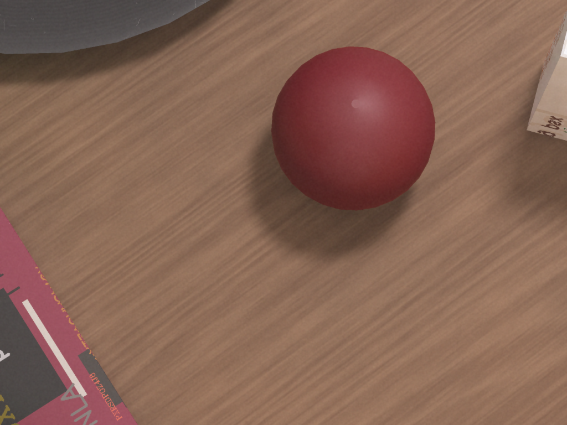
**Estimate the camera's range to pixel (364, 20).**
Approximately 617 mm.

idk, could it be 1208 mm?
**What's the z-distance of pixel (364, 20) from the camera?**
About 617 mm.

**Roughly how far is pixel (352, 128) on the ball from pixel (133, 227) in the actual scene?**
My estimate is 97 mm.

